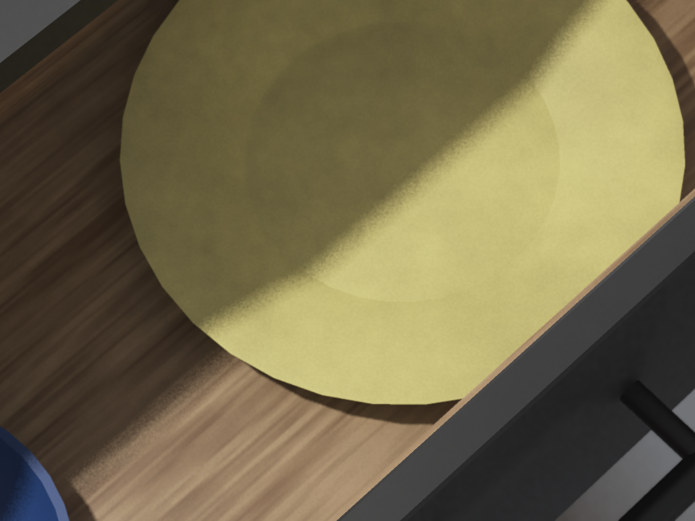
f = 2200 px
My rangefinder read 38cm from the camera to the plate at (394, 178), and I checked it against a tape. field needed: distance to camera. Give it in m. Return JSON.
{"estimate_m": 0.38}
